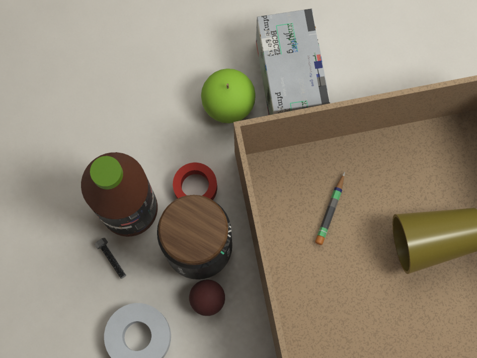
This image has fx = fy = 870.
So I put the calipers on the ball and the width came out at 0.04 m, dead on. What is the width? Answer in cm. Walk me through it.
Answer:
Actual span = 4.0 cm, as given
Answer: 4.0 cm
